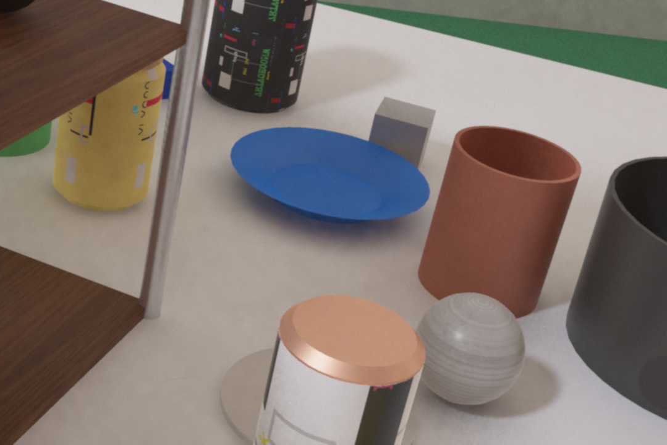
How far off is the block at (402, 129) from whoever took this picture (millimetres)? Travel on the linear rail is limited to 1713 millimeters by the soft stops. 860 millimeters.
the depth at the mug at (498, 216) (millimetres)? 678 millimeters.
